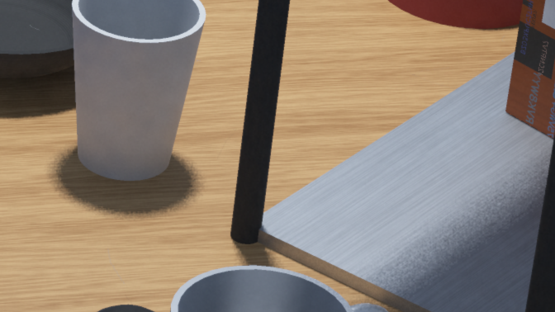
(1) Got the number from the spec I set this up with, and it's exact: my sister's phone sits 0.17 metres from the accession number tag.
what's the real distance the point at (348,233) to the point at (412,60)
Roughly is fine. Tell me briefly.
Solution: Looks like 0.2 metres.
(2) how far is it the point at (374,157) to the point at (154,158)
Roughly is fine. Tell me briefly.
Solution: About 0.1 metres apart.
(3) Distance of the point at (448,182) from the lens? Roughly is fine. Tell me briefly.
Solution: The point at (448,182) sits about 2 metres away.
